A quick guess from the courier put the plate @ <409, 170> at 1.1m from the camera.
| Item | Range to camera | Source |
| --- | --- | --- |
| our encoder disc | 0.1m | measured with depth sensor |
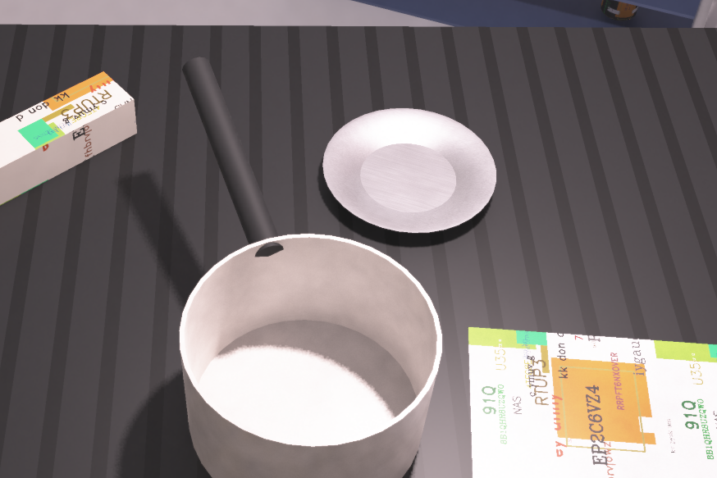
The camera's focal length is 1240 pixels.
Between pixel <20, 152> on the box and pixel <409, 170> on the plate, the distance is 0.32m.
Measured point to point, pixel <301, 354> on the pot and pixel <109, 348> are 0.14m apart.
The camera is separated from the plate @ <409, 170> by 1.03m.
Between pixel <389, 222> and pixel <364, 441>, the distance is 0.26m.
